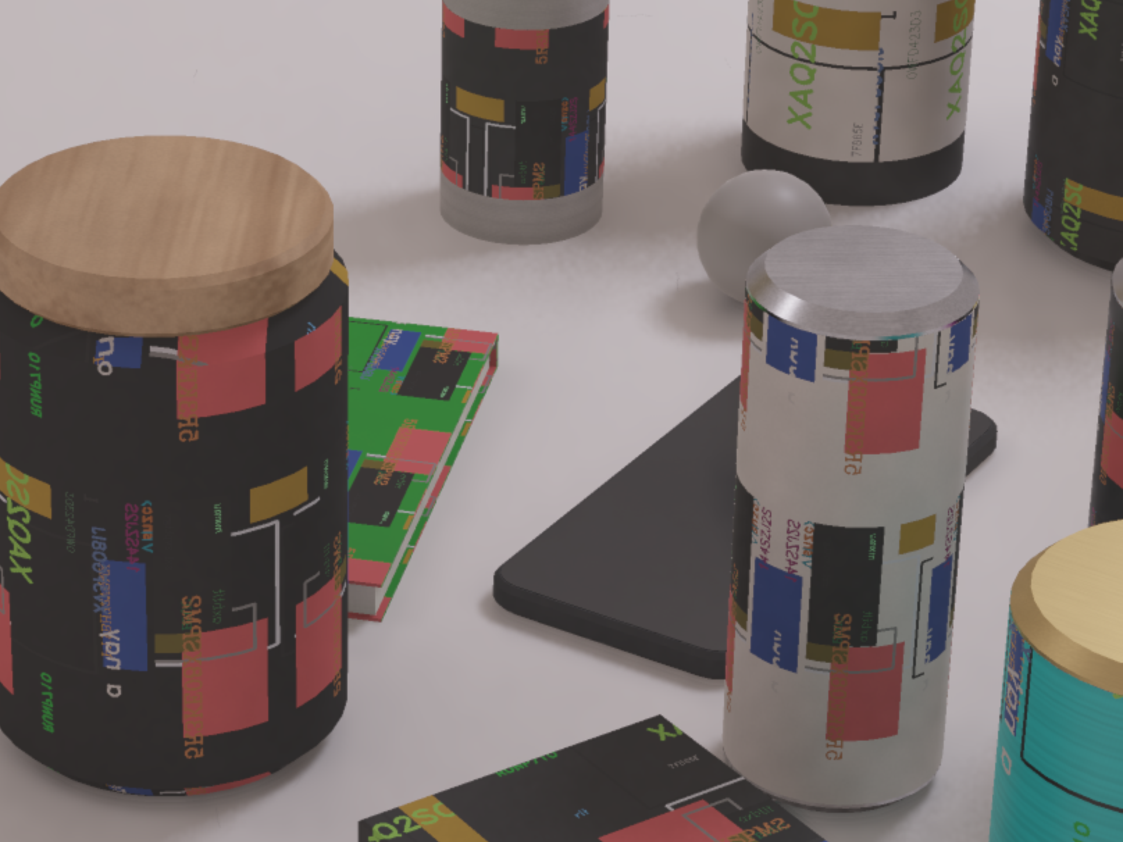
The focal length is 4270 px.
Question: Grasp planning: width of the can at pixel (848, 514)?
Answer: About 0.052 m.

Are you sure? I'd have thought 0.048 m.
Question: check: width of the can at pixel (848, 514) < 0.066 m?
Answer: Yes.

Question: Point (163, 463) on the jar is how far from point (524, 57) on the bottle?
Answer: About 0.325 m.

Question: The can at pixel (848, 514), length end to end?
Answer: About 0.14 m.

